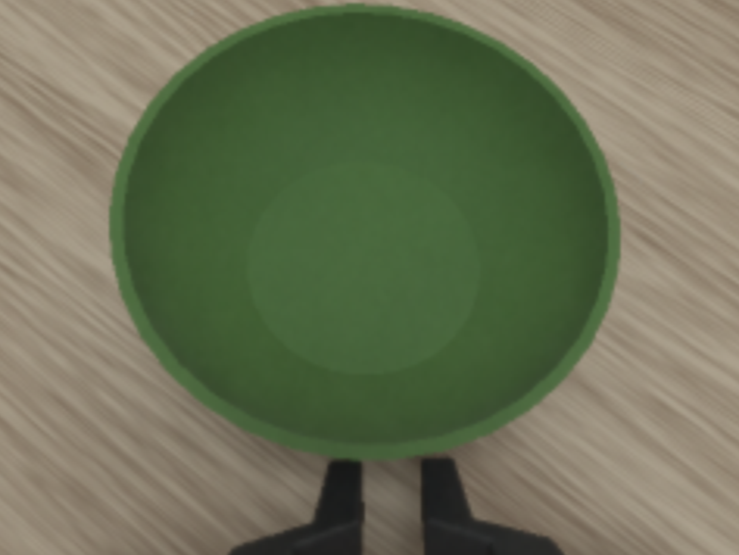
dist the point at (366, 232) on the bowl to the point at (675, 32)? Roughly 12.9 centimetres in a straight line.
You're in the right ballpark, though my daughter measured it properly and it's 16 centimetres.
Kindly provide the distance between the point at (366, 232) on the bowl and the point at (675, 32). I'll go with the given 16 centimetres.
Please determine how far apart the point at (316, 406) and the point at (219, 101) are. I get 10.3 centimetres.
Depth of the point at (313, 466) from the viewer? It's 24.5 centimetres away.
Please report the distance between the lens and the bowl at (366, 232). 27.1 centimetres from the camera.
